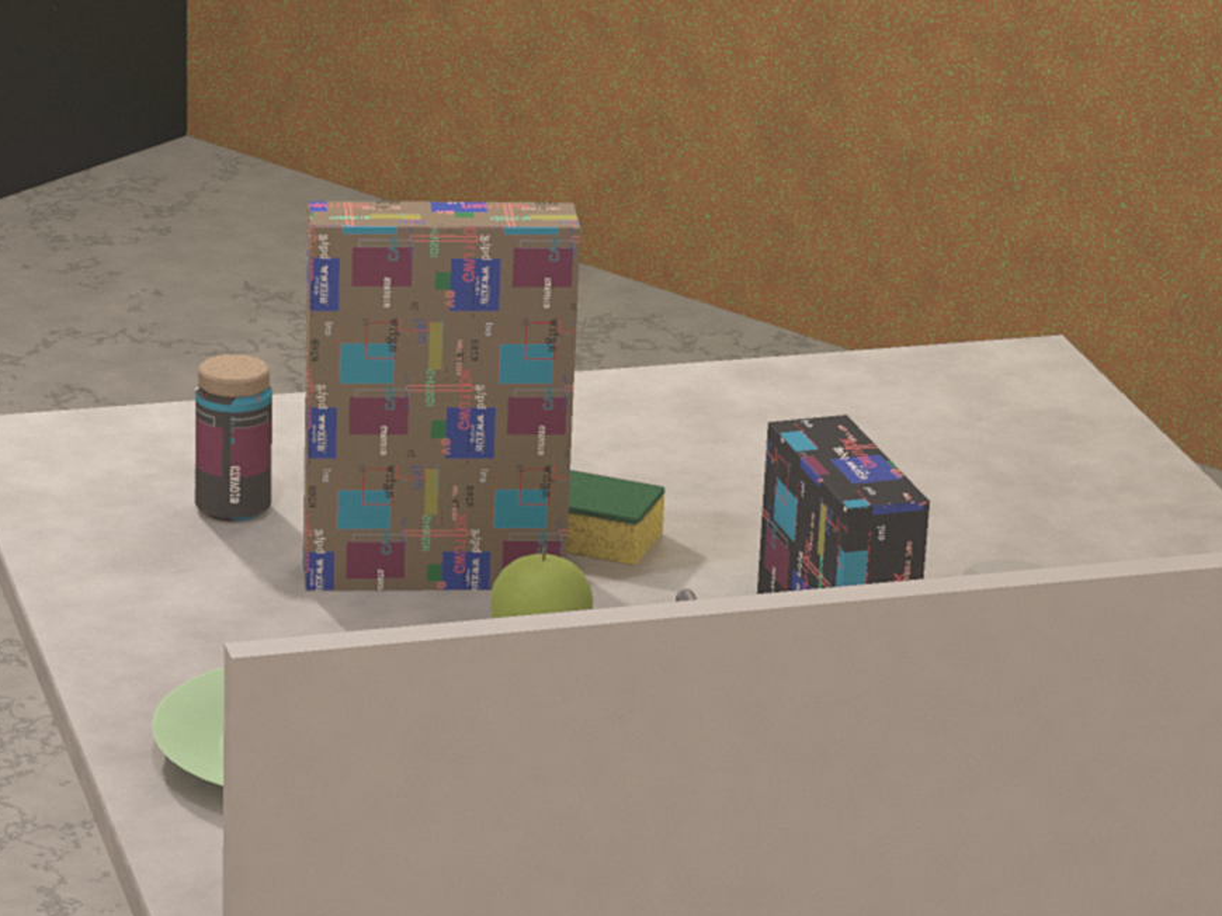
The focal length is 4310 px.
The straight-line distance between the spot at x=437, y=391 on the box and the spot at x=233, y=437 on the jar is 0.21 meters.
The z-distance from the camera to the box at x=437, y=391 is 3.25 meters.
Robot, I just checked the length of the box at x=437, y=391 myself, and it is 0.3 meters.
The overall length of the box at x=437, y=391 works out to 0.3 meters.
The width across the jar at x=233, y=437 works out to 0.06 meters.
